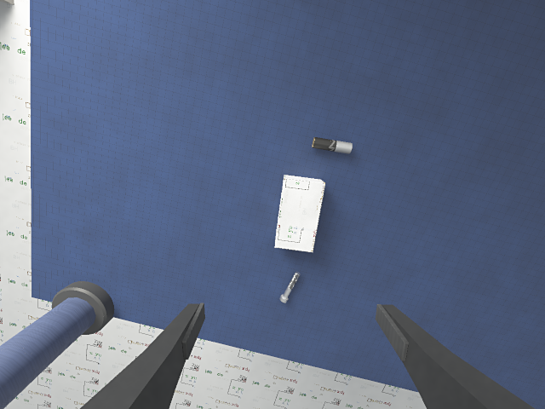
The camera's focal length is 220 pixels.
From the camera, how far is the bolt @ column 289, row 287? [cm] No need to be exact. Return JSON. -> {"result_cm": 35}
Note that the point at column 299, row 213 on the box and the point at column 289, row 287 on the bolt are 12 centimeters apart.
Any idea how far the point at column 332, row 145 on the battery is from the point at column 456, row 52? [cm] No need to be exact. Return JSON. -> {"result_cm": 17}
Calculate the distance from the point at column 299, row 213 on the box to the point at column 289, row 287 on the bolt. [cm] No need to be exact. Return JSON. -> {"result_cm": 12}
